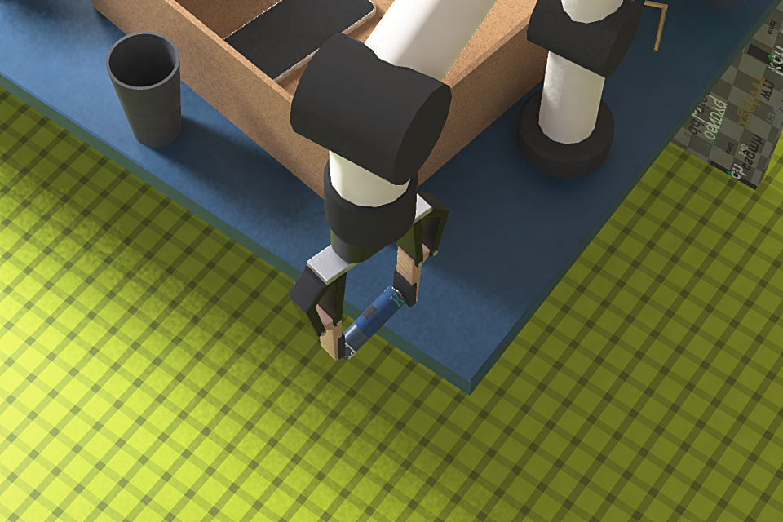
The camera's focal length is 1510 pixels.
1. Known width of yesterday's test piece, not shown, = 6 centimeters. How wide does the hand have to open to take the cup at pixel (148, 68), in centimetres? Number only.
6
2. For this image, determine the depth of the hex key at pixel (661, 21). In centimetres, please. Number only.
157.7
